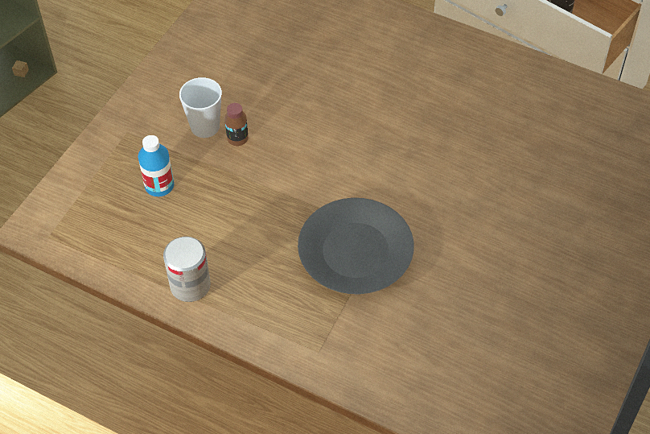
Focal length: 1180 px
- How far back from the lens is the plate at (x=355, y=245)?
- About 2.2 metres.
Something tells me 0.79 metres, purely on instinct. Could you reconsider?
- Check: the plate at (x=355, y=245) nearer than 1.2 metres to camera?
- Nope.
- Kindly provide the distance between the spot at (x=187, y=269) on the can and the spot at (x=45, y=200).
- About 0.39 metres.
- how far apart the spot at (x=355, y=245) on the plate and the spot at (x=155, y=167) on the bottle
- About 0.4 metres.
